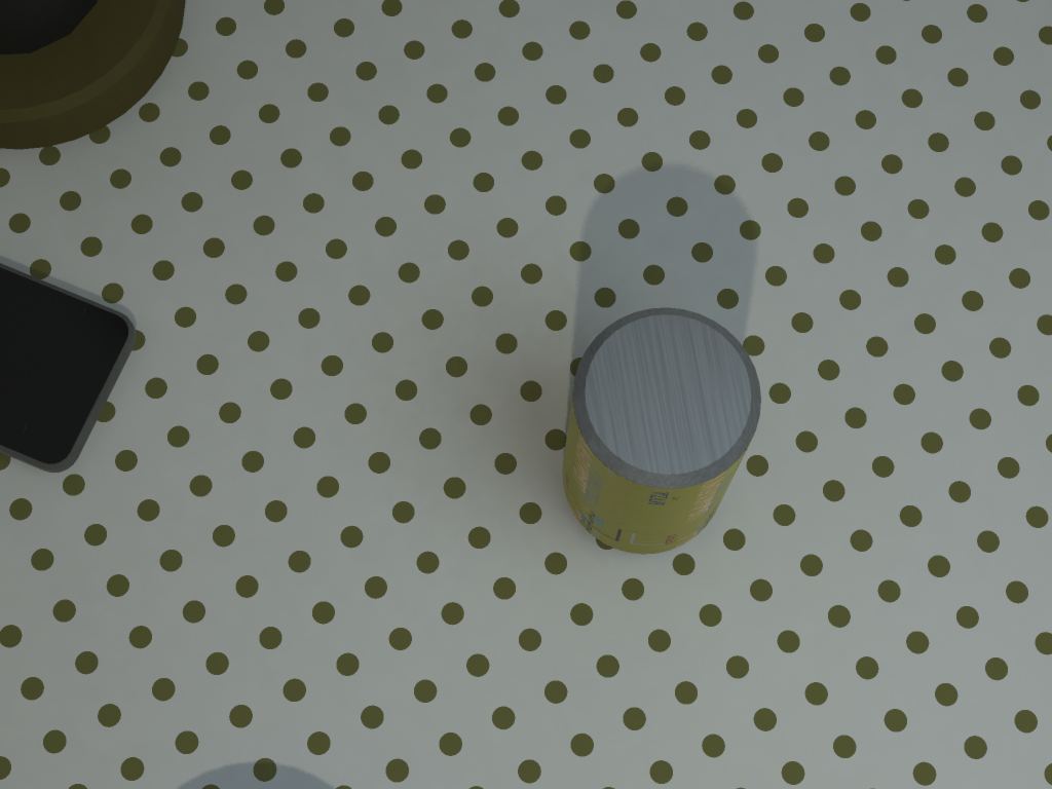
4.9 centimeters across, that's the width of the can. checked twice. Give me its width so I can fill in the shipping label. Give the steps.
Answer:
Actual size ≈ 4.9 cm (given)
There's nothing to calculate: the width is 4.9 cm.
